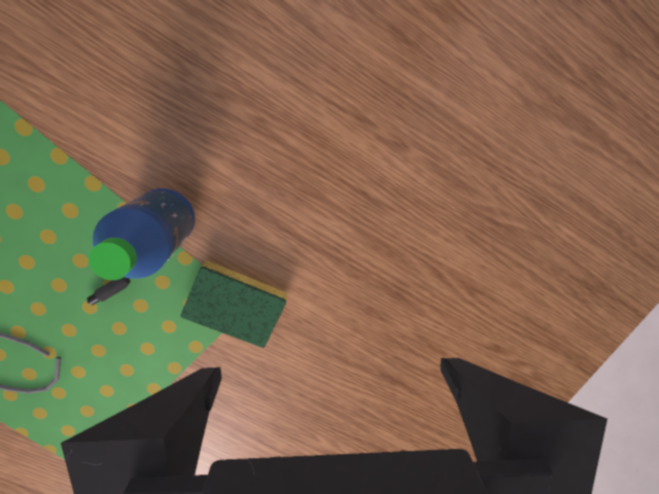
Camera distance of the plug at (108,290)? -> Seen from the camera, the plug at (108,290) lies at a depth of 45 cm.
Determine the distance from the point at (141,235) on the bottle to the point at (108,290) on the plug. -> The point at (141,235) on the bottle and the point at (108,290) on the plug are 15.4 cm apart.
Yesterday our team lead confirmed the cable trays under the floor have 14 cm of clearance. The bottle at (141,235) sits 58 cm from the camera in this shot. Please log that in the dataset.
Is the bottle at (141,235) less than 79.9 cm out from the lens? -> Yes
